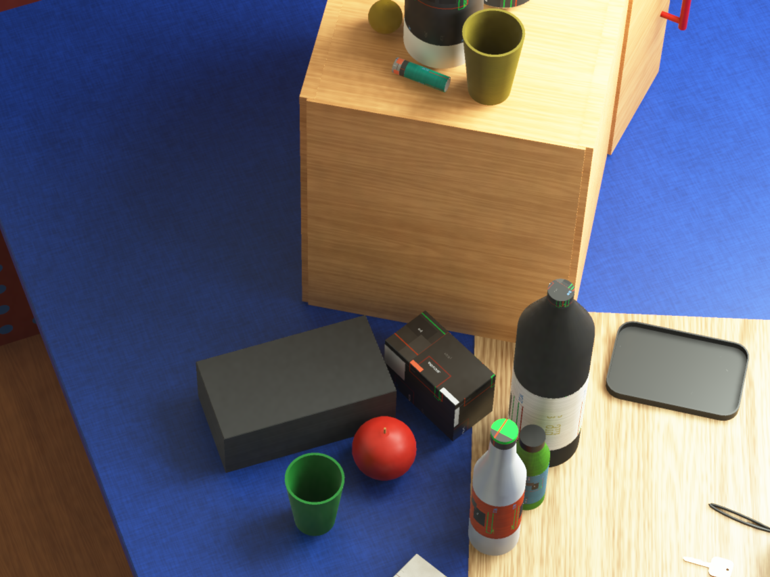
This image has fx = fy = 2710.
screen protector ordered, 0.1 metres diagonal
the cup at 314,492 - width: 0.06 metres
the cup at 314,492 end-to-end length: 0.1 metres
